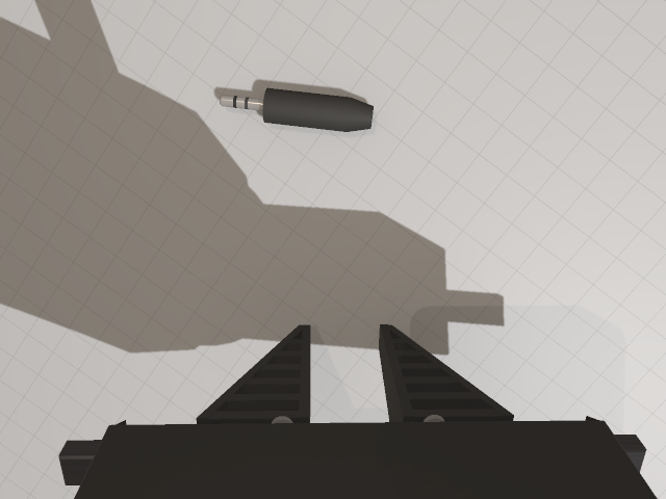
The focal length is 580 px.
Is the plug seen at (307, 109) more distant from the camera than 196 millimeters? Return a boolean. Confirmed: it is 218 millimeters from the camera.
True

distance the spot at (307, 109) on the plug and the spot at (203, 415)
115 millimeters

